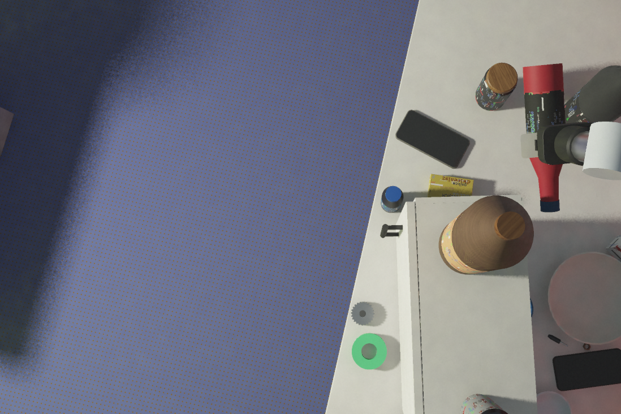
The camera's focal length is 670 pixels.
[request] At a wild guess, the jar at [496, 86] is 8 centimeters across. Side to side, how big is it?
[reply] 6.2 centimeters
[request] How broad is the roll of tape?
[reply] 6.9 centimeters
